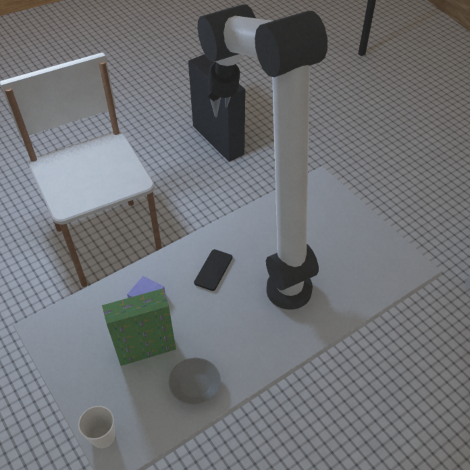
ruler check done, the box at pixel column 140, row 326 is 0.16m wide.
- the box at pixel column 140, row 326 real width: 0.16m
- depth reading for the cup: 1.57m
